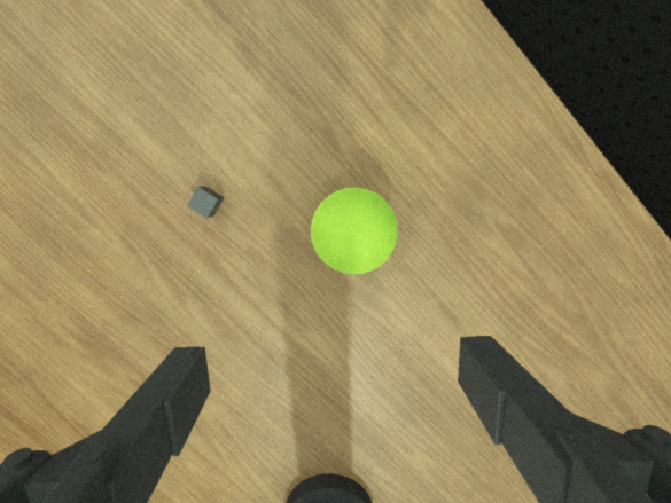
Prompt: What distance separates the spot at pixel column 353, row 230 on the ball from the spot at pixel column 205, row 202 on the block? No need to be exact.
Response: Approximately 13 centimetres.

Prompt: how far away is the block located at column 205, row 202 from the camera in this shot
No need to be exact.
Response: Approximately 28 centimetres.

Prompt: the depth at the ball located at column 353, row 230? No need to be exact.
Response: Approximately 24 centimetres.

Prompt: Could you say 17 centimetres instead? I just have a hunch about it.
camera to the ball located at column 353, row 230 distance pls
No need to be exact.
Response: Approximately 24 centimetres.

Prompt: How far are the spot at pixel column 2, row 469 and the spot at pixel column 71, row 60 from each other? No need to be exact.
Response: Approximately 32 centimetres.

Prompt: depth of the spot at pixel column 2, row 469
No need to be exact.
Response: Approximately 7 centimetres.

